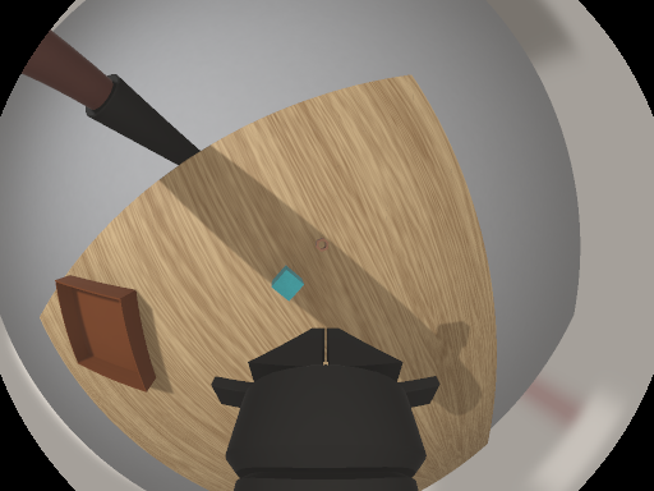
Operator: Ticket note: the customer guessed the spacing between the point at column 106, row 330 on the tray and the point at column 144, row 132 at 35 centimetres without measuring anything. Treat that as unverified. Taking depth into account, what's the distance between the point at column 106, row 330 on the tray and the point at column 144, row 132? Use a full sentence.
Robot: In the real scene, the point at column 106, row 330 on the tray and the point at column 144, row 132 are separated by 41.1 centimetres, point to point.
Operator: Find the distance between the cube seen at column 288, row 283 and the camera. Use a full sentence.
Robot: The cube seen at column 288, row 283 sits 26.2 centimetres from the camera.
